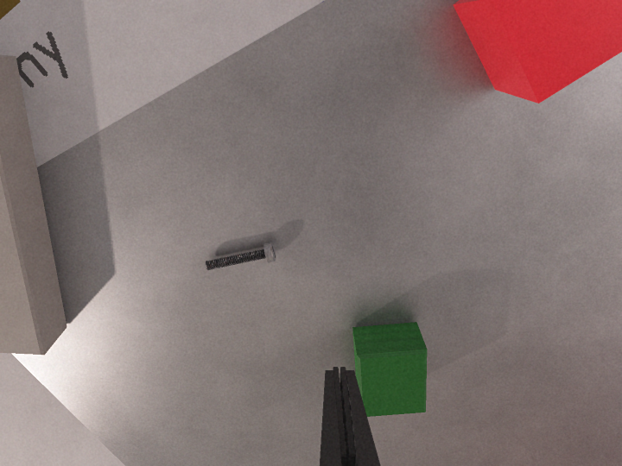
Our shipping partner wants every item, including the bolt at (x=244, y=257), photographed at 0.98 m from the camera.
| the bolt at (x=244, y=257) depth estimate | 0.171 m |
